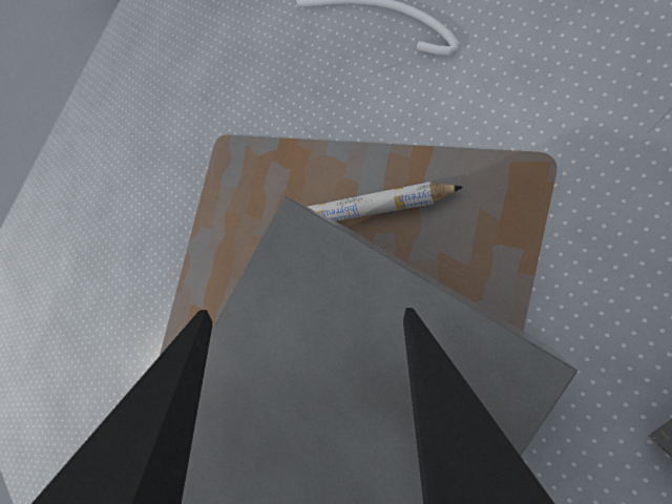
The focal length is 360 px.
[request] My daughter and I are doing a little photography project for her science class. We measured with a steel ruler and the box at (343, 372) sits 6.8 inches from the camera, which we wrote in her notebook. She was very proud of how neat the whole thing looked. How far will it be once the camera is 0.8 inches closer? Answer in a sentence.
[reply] That would be 6 inches.
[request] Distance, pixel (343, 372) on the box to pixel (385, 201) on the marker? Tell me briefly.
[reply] 5.1 inches
